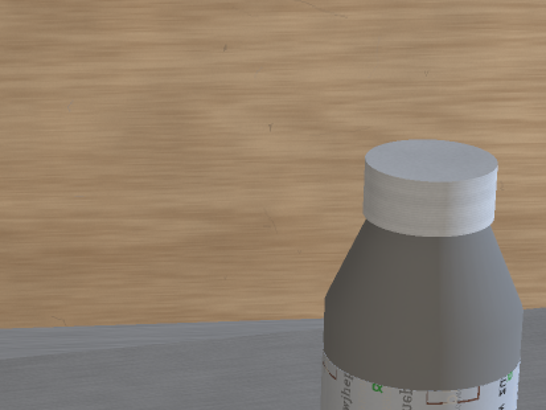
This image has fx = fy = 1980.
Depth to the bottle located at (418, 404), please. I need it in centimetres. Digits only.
44.9
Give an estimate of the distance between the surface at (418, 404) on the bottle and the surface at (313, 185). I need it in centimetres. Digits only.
56.3
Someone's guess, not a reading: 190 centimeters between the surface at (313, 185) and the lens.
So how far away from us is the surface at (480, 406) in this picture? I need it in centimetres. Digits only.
45.3
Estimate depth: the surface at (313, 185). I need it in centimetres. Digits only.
100.9
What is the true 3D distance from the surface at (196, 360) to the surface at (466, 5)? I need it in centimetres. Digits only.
40.8
